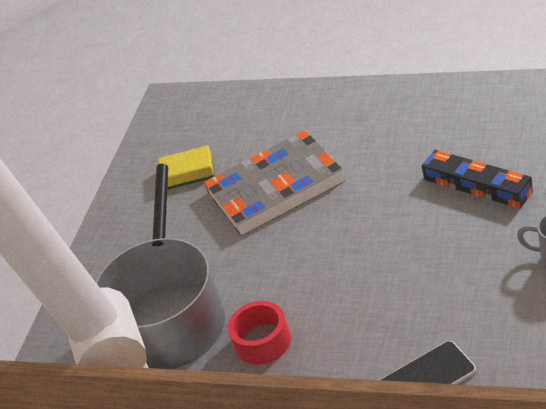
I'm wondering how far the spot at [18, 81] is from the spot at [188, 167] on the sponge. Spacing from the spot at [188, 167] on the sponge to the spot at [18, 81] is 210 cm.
From what you told me, 210 cm.
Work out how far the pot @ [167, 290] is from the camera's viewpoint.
The camera is 211 cm from the pot @ [167, 290].
